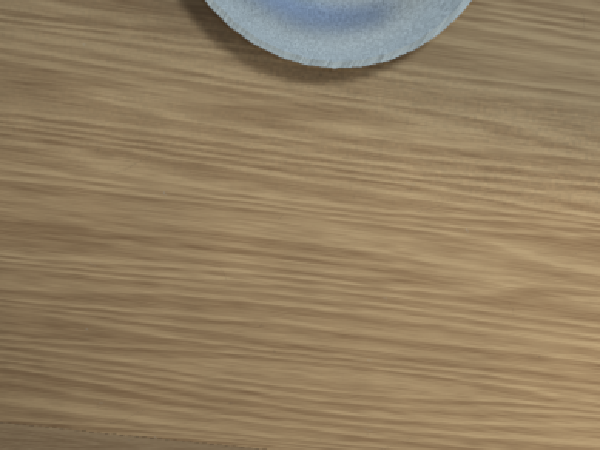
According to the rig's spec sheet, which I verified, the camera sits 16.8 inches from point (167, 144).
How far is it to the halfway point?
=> 8.4 inches.
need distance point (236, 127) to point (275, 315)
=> 4.2 inches.
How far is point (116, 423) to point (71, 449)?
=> 46 inches.
